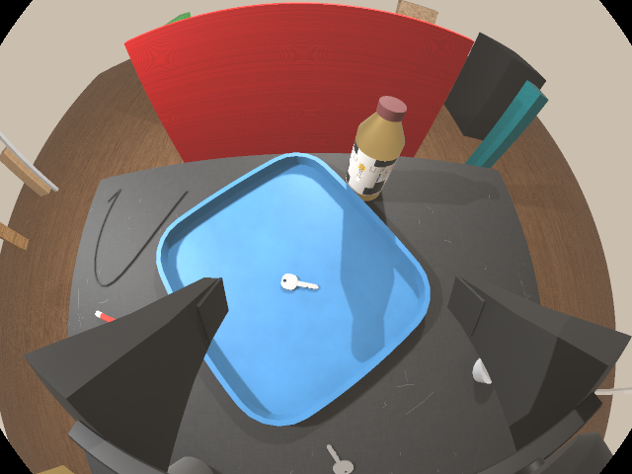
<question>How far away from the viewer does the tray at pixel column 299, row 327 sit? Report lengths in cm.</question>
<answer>The tray at pixel column 299, row 327 sits about 25.3 centimeters away.</answer>
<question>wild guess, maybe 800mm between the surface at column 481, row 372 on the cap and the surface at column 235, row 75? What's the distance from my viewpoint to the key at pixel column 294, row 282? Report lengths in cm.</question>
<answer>I'd say 26.9 centimeters.</answer>
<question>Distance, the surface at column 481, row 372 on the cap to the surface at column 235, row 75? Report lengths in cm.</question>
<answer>It's about 78 centimeters.</answer>
